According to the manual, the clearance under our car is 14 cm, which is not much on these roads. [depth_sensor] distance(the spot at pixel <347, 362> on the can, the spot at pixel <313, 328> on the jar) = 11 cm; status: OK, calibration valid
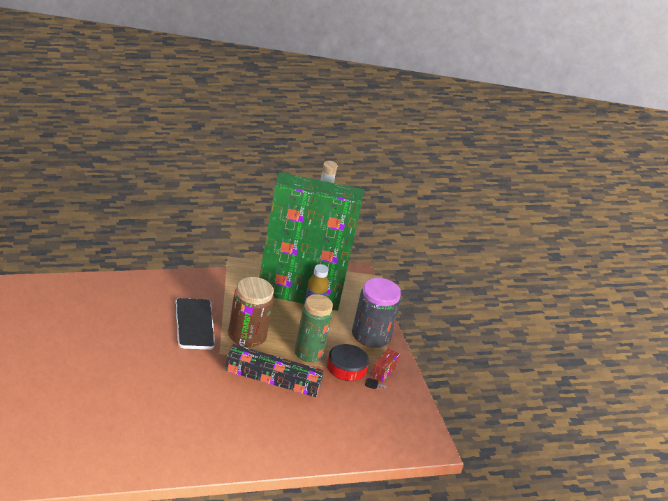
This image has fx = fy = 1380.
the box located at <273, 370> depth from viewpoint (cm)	294
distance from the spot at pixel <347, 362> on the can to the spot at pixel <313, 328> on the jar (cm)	11
